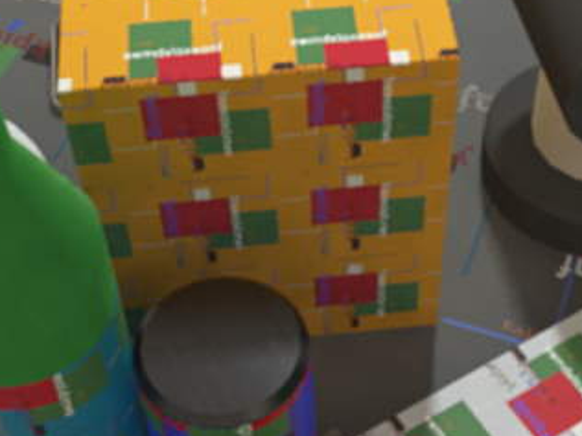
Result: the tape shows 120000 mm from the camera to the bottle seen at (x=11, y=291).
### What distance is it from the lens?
I think there's been a mix-up: it looks like 451 mm, not 120000 mm.

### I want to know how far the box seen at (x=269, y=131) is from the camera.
543 mm

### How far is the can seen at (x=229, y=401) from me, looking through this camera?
523 mm

